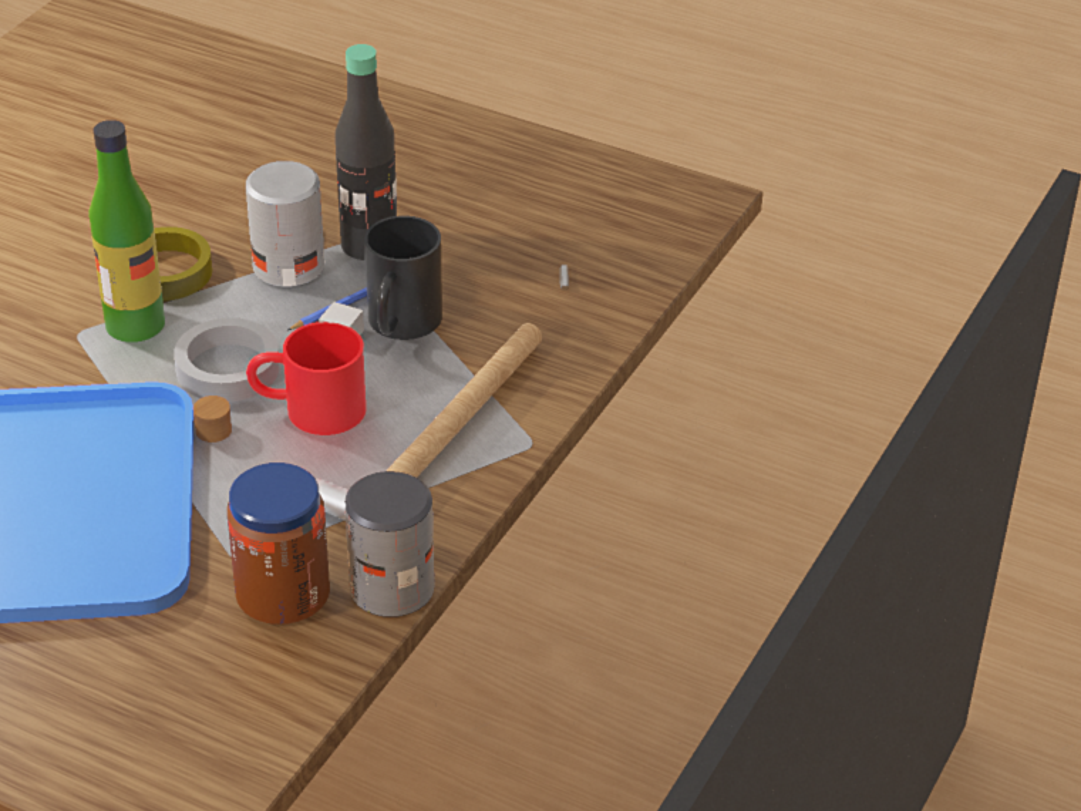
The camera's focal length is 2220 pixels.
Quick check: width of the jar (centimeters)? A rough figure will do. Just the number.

8

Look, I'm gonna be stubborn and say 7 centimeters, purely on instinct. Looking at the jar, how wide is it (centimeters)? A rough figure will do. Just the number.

8

